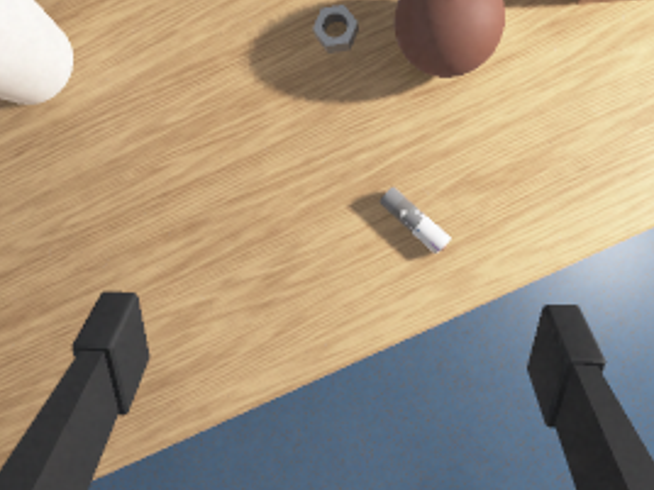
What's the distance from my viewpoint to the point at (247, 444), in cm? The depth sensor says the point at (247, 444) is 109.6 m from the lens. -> It looks closer to 109.6 centimetres, so I'd double-check that 109.6 m.
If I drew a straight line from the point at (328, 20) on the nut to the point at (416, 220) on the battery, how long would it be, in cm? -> That's roughly 14.7 centimetres.
